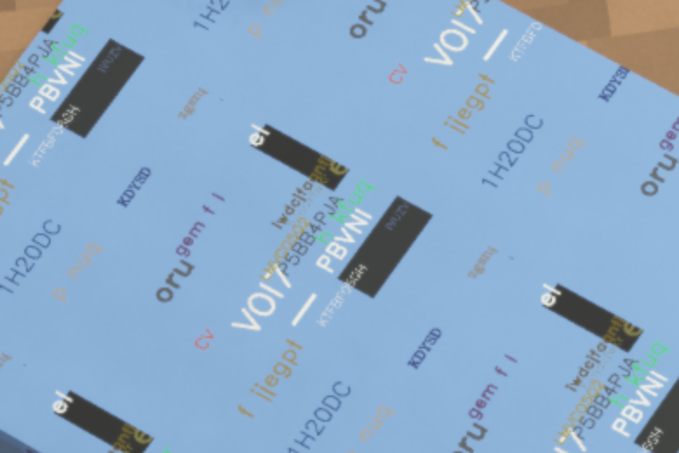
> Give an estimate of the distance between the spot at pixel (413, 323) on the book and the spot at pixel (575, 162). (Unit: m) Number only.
0.04
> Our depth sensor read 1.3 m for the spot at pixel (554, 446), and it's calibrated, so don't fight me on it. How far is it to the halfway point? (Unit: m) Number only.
0.65
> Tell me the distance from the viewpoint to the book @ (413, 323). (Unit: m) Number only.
1.31
